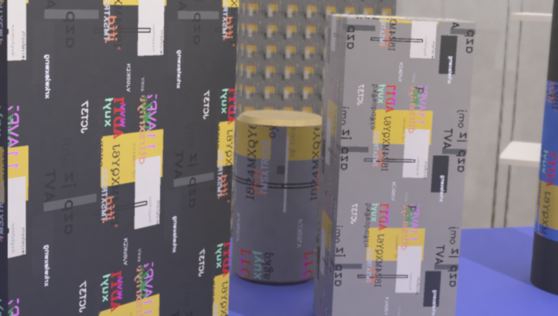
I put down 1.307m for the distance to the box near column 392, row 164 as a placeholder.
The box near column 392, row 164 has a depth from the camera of 0.609m.
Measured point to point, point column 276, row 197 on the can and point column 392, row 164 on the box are 0.142m apart.
